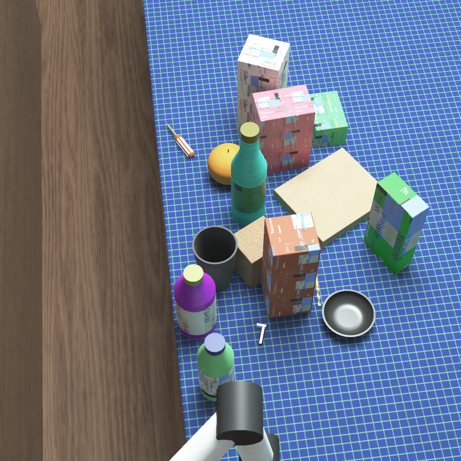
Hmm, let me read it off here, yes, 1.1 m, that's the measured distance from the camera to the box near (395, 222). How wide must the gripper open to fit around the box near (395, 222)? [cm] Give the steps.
Distance: about 110.0 cm (as stated)
Endpoints: (369, 215), (420, 232)
Apparent size = sqrt((420 - 369)^2 + (232 - 215)^2) = 54 px
Focal length: about 850 px
True size = distance * apparent size / focal length = 110.0 * 54 / 850 = 7.0 cm
